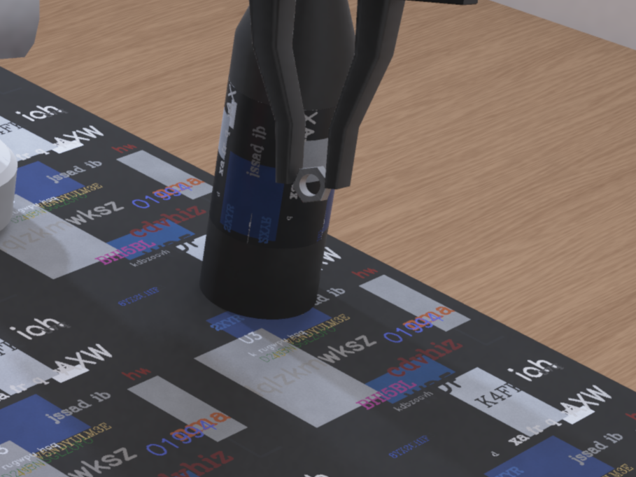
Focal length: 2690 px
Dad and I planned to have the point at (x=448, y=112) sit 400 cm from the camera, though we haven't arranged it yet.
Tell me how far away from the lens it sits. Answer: Close to 389.5 cm.
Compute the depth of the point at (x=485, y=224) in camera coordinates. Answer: Its depth is about 358.4 cm.
